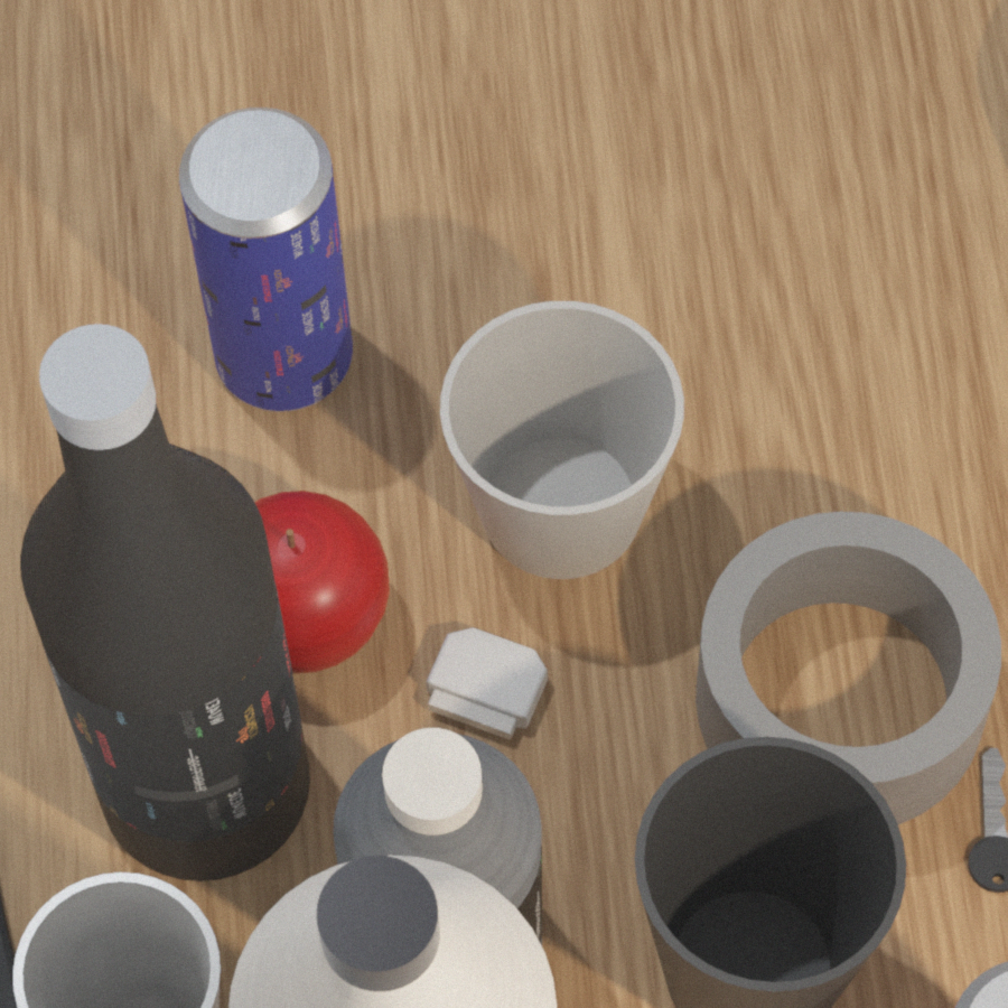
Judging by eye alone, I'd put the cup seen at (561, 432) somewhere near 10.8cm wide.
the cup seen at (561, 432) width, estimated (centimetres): 8.4
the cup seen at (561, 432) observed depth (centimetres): 116.6
